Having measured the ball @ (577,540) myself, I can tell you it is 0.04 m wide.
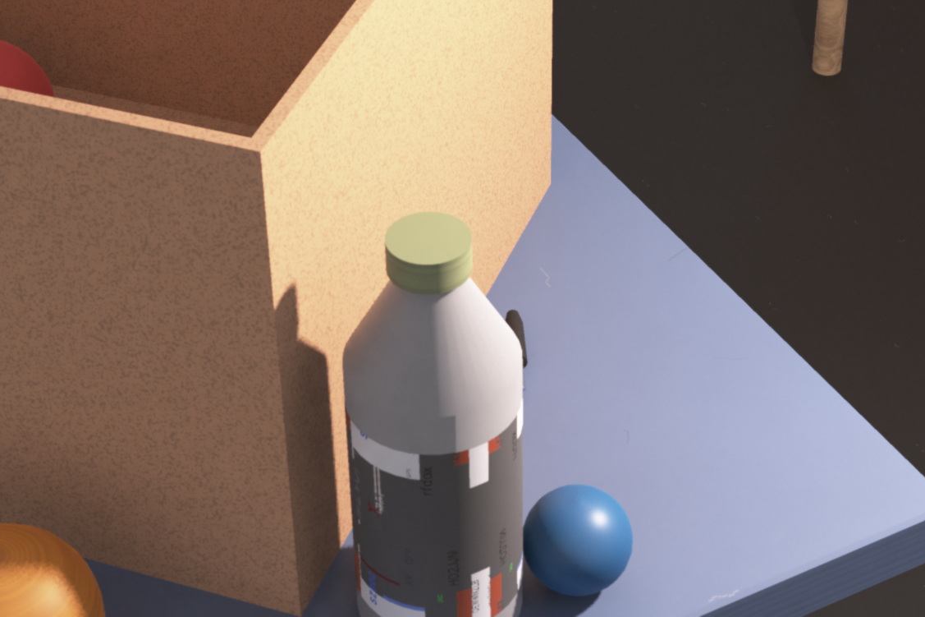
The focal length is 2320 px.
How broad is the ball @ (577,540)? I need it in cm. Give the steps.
Physical size = 4.0 cm (your figure)
So the width is 4.0 cm.
